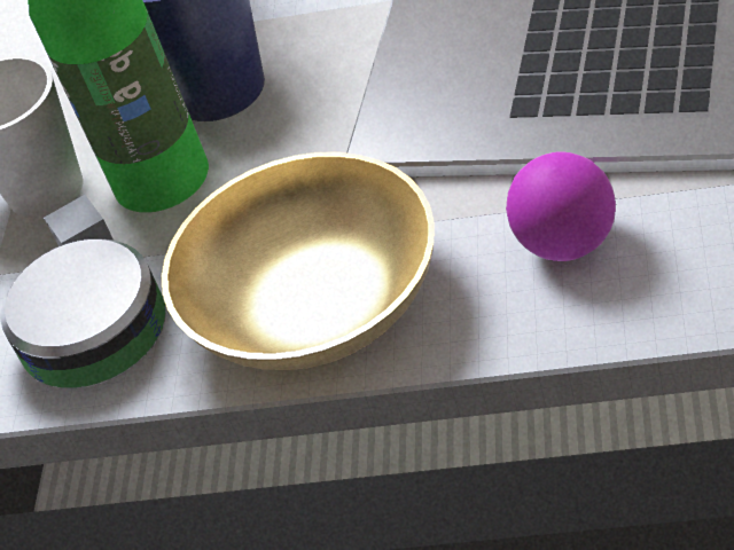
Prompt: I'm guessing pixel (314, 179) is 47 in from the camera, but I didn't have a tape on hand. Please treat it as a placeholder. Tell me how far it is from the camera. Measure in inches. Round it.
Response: About 36 in

